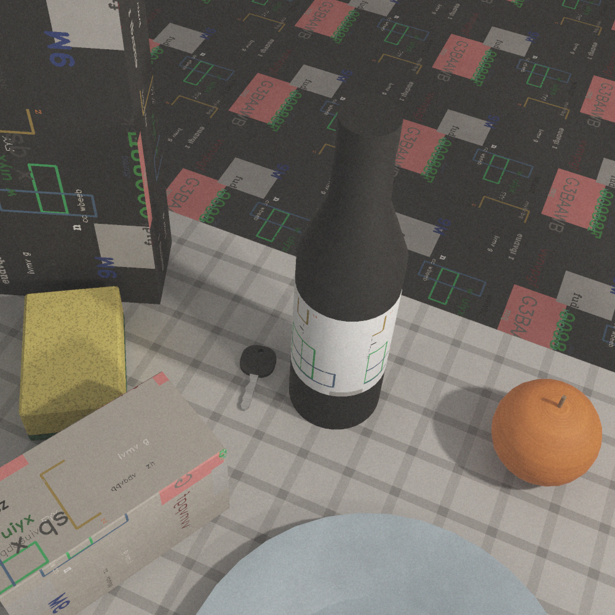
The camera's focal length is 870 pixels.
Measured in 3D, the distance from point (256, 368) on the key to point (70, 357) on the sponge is 0.12 m.
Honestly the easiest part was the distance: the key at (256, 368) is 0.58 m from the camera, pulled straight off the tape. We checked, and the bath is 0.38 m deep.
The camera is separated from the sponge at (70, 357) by 0.54 m.
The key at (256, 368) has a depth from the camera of 0.58 m.
